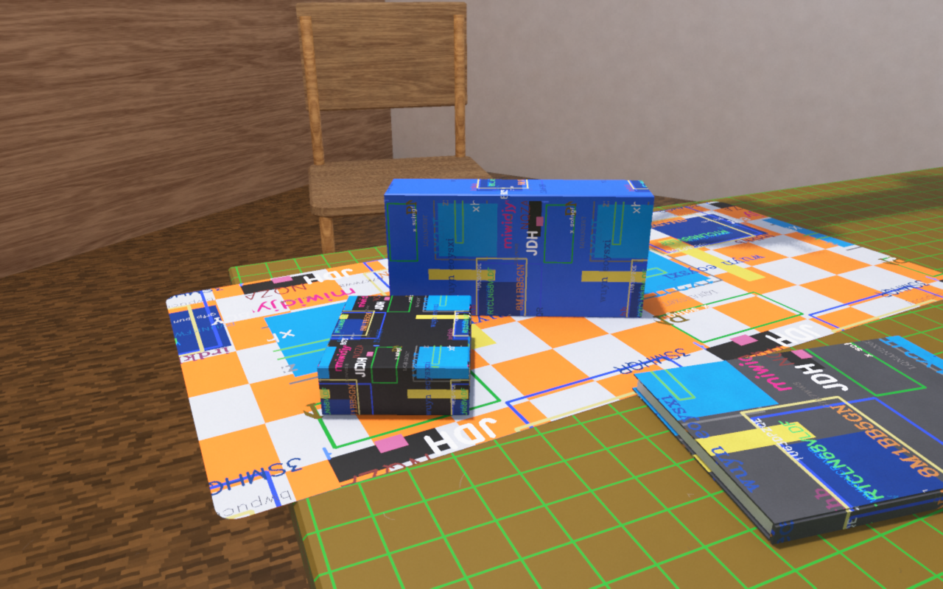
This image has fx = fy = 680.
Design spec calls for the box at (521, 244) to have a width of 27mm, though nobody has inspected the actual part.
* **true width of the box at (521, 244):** 90mm
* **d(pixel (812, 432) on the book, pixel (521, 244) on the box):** 200mm
